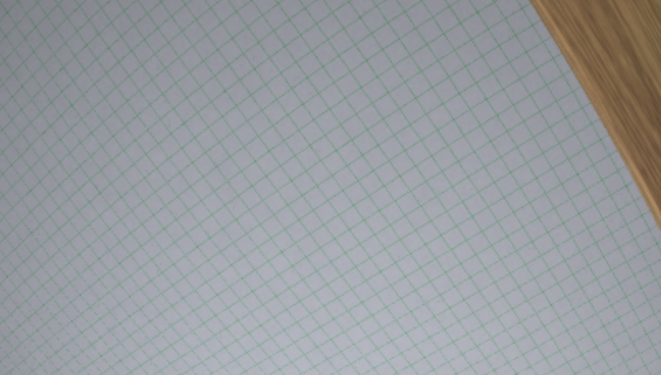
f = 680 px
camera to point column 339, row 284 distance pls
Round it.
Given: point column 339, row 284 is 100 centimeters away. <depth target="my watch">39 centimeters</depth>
It's 100 centimeters away.
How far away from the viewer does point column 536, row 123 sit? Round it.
Depth: 88 centimeters.
